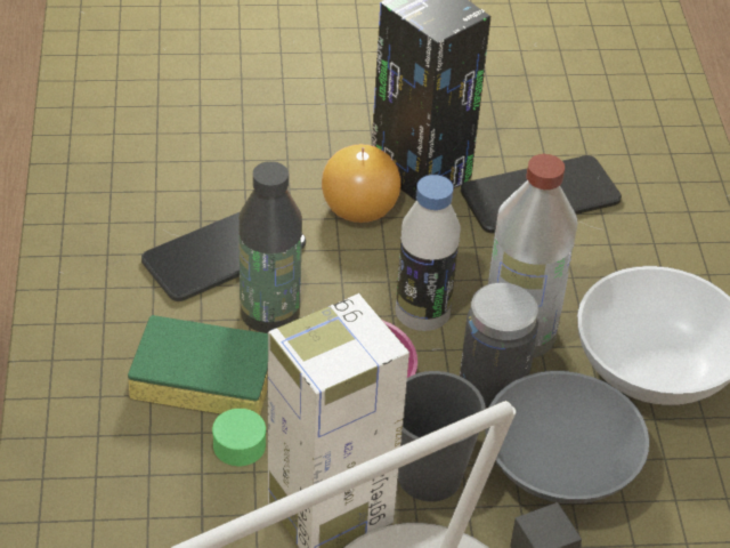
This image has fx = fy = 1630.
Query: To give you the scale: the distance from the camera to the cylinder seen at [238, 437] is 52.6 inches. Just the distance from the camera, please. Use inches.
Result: 52.6
